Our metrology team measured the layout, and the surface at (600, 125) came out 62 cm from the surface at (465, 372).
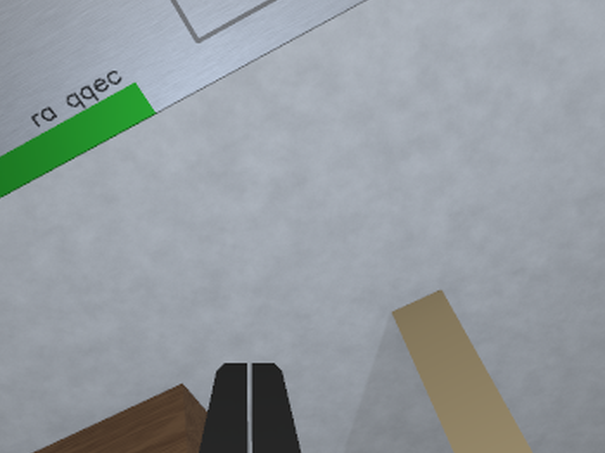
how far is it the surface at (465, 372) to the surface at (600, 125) 62 cm
